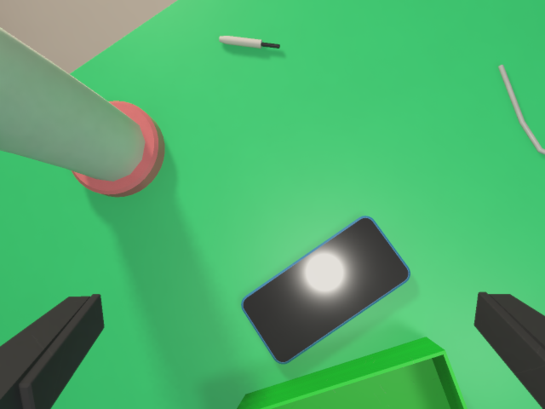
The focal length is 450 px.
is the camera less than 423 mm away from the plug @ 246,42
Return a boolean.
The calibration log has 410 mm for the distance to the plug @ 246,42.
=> true
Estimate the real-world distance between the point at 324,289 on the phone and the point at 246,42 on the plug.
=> ~230 mm
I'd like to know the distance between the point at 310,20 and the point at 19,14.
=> ~1373 mm
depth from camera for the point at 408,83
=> ~396 mm
